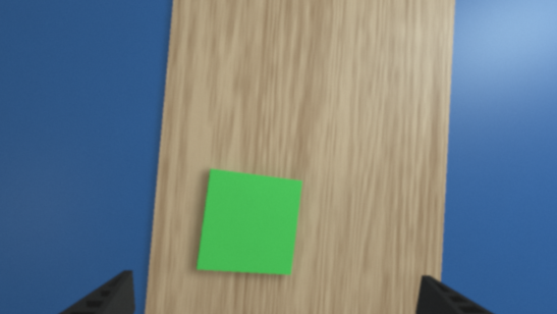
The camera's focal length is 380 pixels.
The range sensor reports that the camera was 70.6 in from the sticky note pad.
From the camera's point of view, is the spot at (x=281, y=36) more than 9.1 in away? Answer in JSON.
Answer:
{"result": true}
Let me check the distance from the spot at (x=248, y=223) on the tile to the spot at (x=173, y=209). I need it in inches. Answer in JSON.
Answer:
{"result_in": 2.7}
